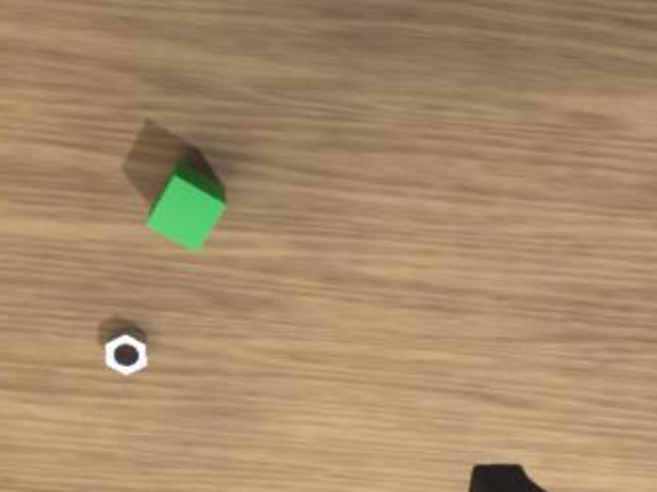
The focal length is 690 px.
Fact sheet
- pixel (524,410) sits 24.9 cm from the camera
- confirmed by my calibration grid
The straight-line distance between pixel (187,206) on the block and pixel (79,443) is 10.1 cm.
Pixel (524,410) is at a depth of 24.9 cm.
